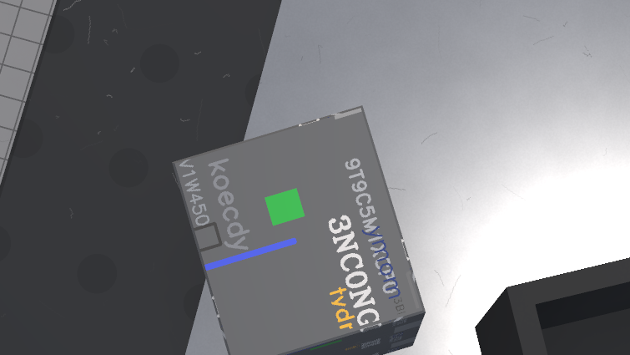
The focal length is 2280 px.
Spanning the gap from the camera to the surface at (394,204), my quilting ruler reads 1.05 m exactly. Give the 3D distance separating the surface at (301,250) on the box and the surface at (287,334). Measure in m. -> 0.03
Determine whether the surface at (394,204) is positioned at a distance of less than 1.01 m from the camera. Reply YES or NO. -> NO.
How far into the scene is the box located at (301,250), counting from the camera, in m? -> 0.81
